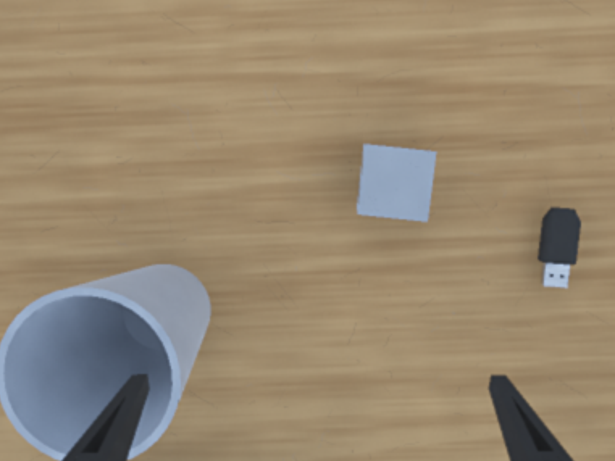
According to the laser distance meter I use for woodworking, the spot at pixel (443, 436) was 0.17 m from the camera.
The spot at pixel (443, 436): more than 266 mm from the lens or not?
no
